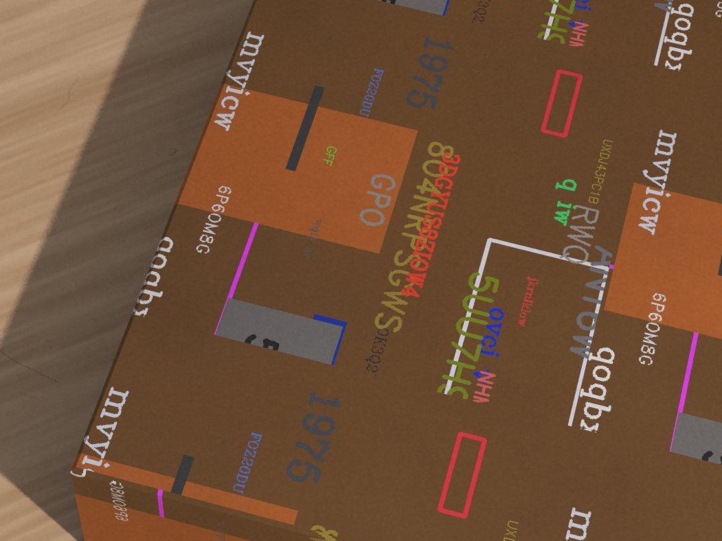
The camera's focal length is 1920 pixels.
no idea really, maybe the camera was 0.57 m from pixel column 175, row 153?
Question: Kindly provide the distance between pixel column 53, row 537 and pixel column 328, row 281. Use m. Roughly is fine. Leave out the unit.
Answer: 0.07

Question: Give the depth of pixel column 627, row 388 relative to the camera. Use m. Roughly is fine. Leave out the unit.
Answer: 0.34

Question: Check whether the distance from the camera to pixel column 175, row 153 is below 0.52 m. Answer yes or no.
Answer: yes

